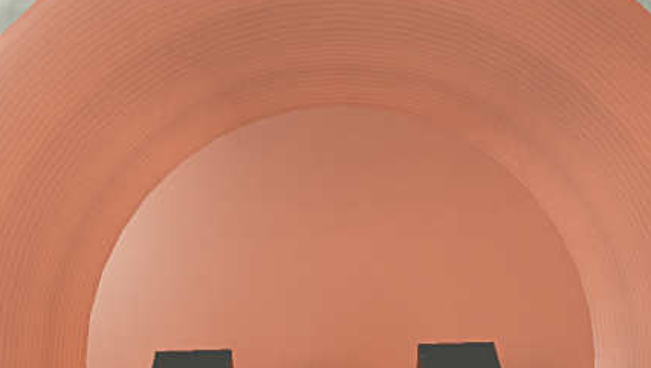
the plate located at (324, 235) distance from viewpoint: 19 centimetres
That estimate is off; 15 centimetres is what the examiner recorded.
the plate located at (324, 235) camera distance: 15 centimetres
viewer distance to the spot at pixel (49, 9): 14.2 centimetres
